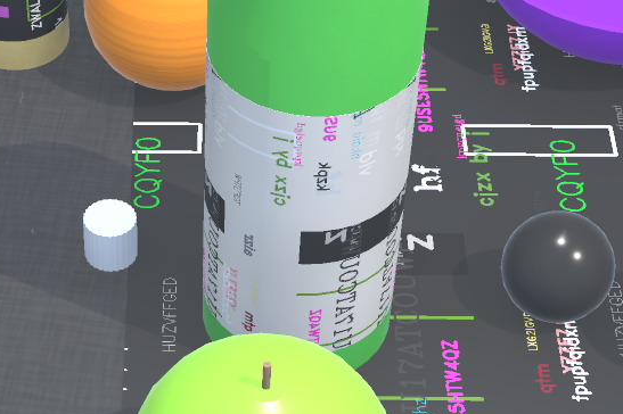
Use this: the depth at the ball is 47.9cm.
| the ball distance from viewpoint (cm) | 47.9 |
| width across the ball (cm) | 2.8 |
